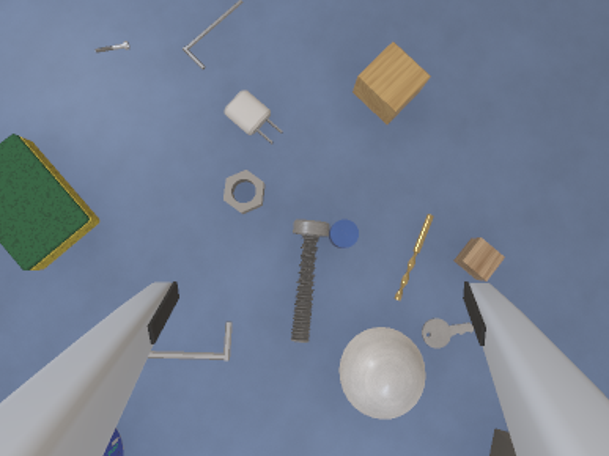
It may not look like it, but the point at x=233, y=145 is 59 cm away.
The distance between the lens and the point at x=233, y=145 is 59 cm.
